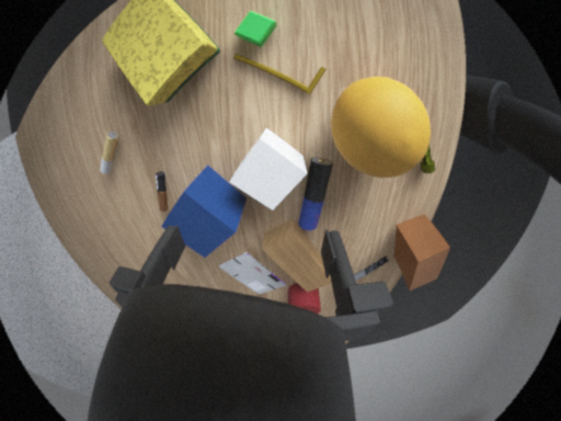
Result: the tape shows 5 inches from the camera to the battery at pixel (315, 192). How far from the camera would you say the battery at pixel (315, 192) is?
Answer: From what you told me, 5 inches.
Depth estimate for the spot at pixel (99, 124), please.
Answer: The depth is 4.1 inches.
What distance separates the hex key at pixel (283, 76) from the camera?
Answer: 3.7 inches from the camera.
